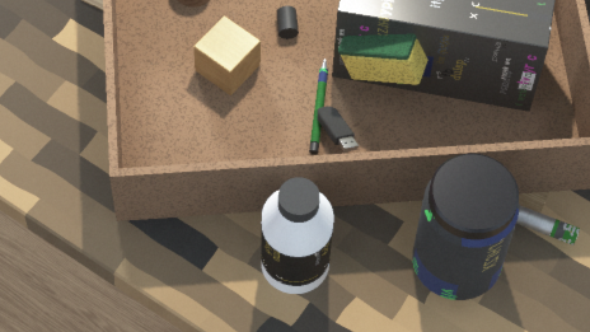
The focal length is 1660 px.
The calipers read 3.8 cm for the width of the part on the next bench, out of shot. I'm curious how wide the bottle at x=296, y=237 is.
5.1 cm
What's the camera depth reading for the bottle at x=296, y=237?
119.5 cm
